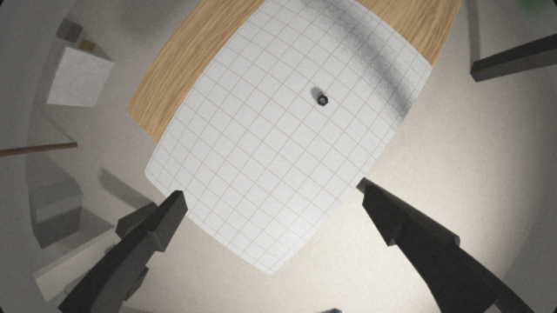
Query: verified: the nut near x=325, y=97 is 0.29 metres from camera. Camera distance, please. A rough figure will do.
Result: 0.29 metres
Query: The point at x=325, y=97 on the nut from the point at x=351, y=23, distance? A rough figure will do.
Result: 0.16 metres
